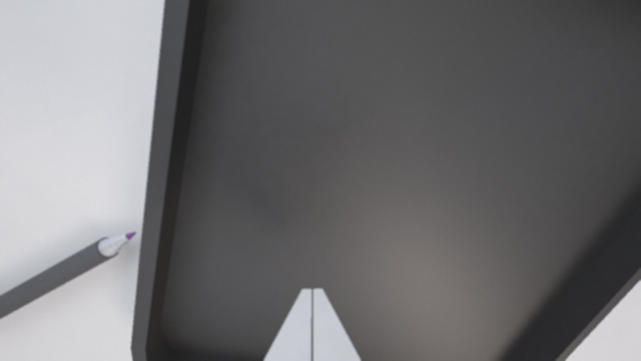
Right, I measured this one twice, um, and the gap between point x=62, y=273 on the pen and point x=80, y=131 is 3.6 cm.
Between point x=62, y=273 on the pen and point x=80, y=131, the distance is 3.6 cm.
